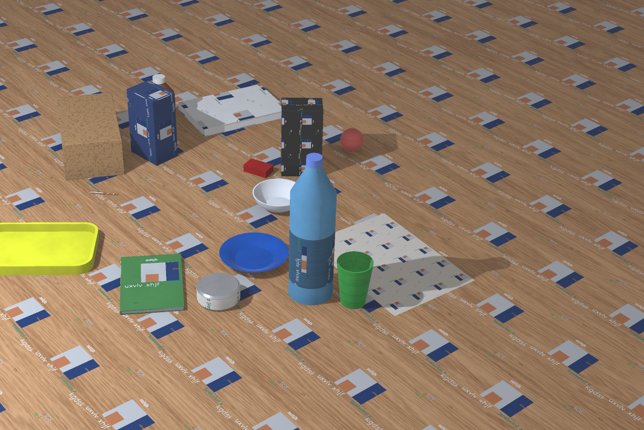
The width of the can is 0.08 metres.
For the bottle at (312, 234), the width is 0.08 metres.
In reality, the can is 0.08 metres wide.
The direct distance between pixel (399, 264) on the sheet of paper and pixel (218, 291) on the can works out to 0.38 metres.
